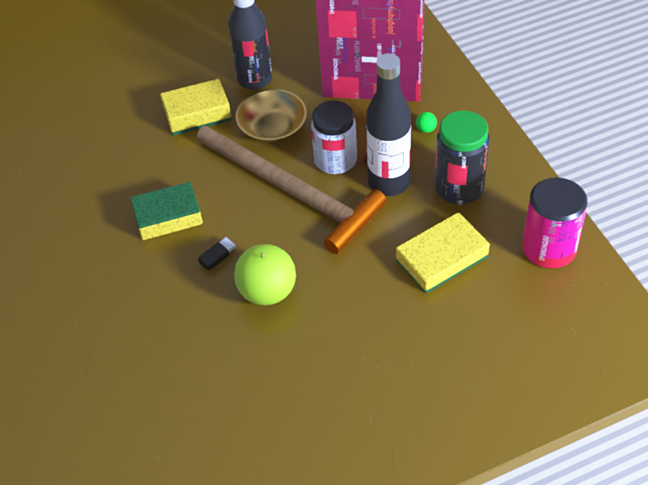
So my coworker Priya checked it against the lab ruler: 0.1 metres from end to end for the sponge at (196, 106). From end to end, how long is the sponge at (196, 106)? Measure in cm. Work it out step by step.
Actual size = 10.0 cm (given)
There's nothing to calculate: the length is 10.0 cm.
